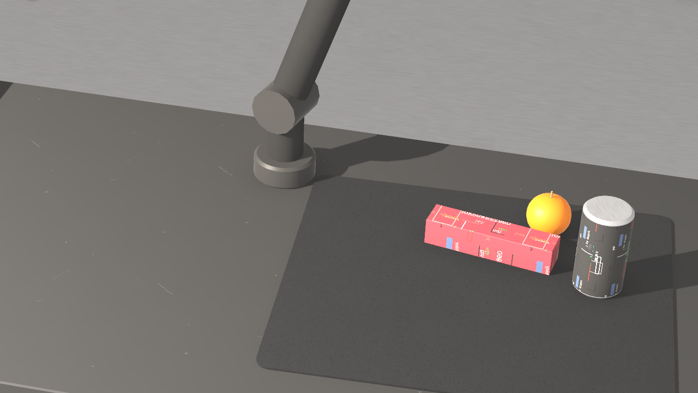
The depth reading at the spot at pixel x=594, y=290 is 2 metres.
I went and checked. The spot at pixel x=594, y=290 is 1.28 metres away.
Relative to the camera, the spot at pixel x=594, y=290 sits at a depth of 1.28 metres.
